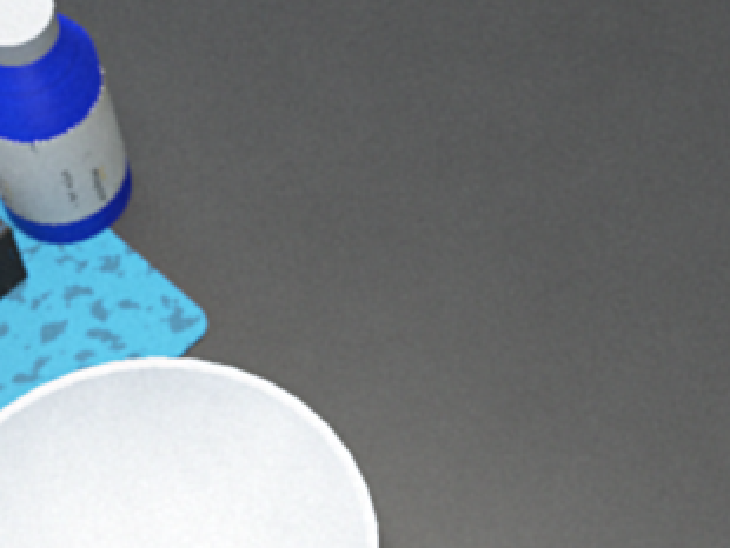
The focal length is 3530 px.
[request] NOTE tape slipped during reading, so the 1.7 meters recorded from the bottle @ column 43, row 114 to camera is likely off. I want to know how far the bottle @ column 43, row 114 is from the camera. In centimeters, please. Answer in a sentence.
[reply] The depth of the bottle @ column 43, row 114 is 125.4 cm.
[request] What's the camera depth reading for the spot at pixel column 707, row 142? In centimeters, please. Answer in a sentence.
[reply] The spot at pixel column 707, row 142 sits 132.2 cm from the camera.
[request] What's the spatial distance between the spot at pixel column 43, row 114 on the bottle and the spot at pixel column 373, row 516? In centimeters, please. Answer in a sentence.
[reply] Taking depth into account, the spot at pixel column 43, row 114 on the bottle and the spot at pixel column 373, row 516 are 19 cm apart.
